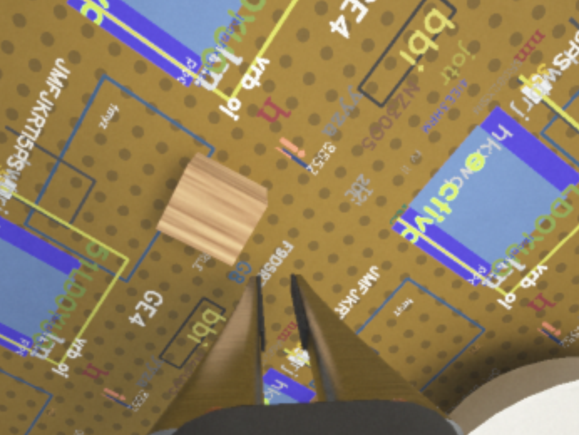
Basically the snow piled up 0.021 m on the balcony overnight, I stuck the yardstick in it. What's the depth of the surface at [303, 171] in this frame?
It's 0.171 m away.
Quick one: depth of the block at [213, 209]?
Close to 0.149 m.
